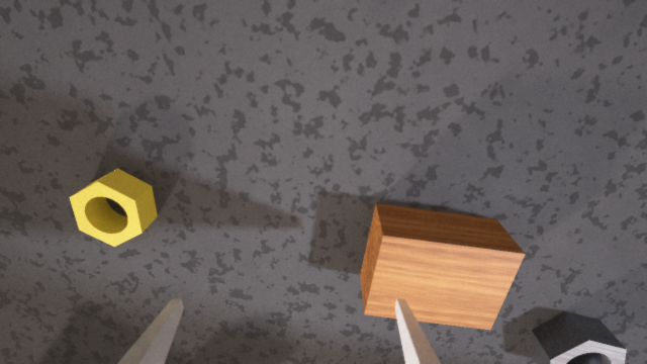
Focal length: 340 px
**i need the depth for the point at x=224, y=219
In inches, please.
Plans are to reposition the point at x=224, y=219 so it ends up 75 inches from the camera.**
6

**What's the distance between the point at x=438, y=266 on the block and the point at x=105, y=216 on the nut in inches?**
5.4

